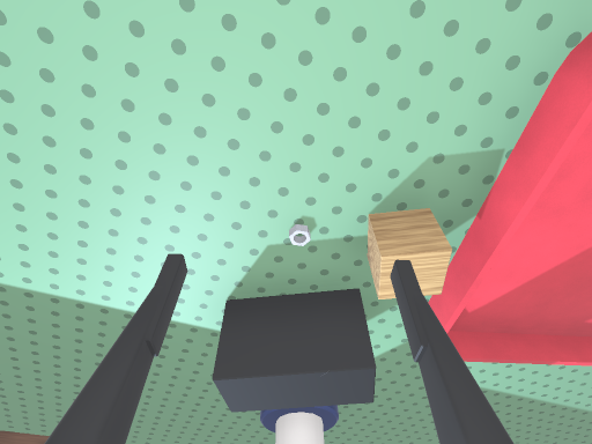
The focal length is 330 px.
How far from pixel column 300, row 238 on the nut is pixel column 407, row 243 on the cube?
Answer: 70 mm
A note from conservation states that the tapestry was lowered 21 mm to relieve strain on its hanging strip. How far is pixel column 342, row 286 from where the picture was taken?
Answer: 261 mm
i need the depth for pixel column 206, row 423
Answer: 426 mm
